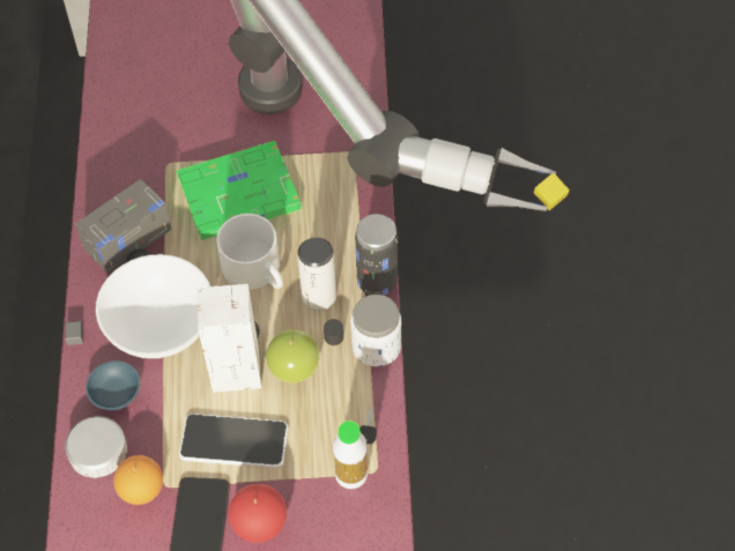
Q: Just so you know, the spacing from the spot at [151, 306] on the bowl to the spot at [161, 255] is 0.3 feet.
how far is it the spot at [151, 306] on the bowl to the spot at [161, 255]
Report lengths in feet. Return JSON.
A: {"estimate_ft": 0.3}
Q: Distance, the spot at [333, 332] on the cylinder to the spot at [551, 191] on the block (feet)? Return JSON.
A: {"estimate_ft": 1.5}
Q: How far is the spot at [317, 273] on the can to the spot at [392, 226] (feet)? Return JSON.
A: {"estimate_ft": 0.5}
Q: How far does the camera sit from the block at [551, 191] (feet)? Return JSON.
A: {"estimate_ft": 8.2}
